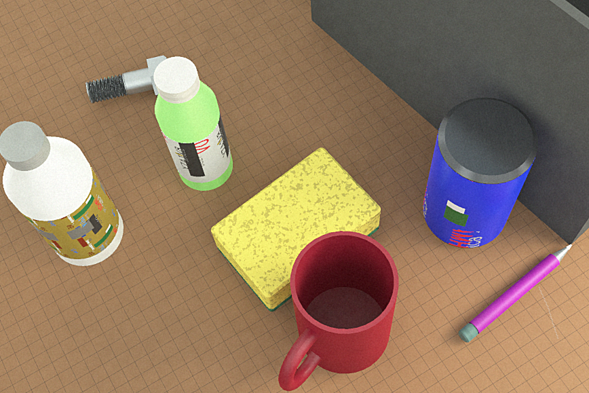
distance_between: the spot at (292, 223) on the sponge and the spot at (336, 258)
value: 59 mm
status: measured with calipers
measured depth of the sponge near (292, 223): 618 mm
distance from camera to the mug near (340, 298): 626 mm
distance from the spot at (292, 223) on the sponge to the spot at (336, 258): 59 mm
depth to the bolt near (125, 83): 698 mm
